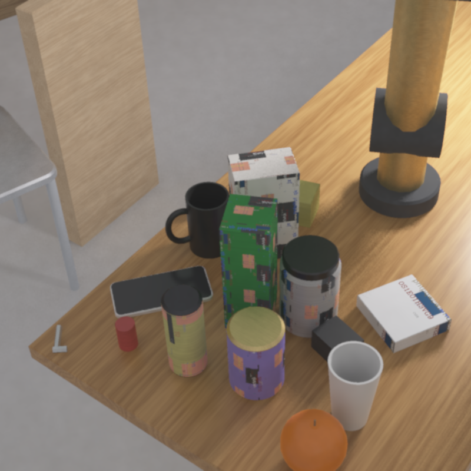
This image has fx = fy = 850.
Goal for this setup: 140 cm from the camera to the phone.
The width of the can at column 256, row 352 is 7.1 cm.
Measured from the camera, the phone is 126 cm away.
